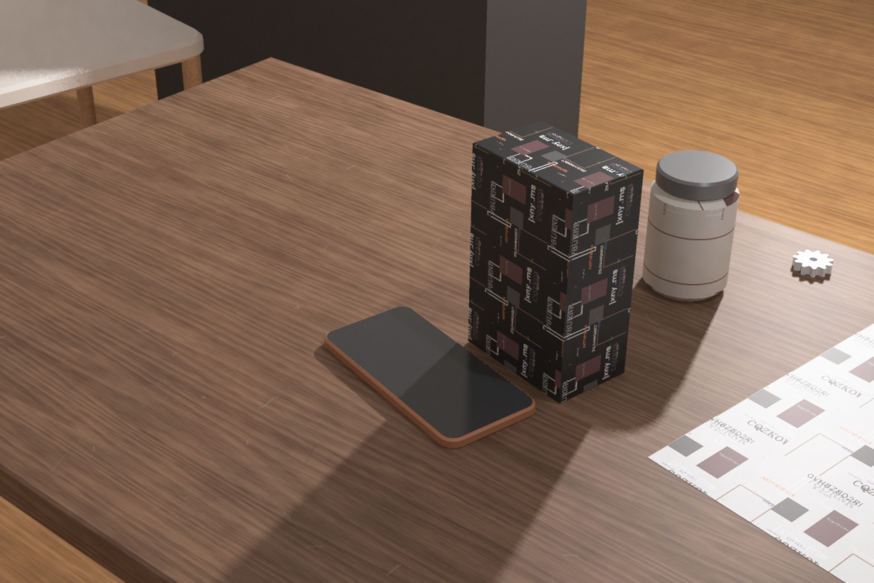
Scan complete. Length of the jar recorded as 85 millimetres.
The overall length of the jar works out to 85 millimetres.
